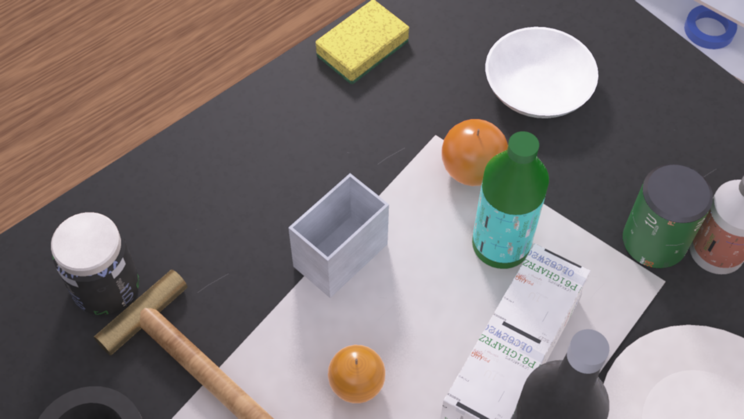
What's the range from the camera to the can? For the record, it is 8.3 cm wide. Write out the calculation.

Physical span ≈ 8.3 cm (given)
Edge pixels: (636, 199), (697, 232)
Span in the image = √((697 − 636)² + (232 − 199)²) = 69 px
Focal length ≈ 1040 px
Depth = focal length × physical span ÷ span in the image = 1040 × 8.3 ÷ 69 = 125.1 cm
